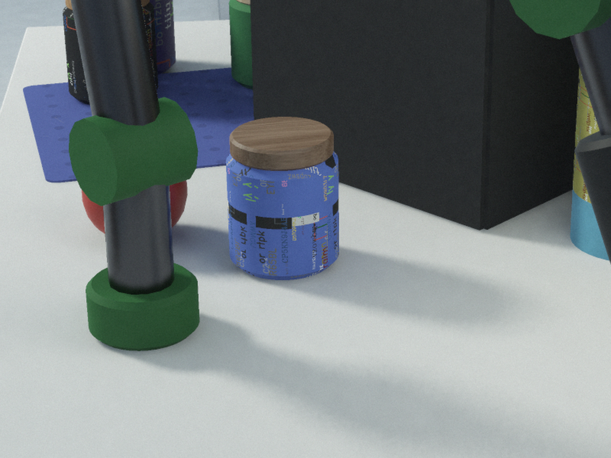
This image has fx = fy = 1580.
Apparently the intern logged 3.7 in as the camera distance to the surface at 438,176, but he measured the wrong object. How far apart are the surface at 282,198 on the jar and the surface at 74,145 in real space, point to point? 6.3 in.
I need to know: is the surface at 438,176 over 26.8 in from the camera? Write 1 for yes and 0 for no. 1
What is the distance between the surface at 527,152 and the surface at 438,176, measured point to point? 2.8 in.
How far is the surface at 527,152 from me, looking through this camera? 47.1 in.
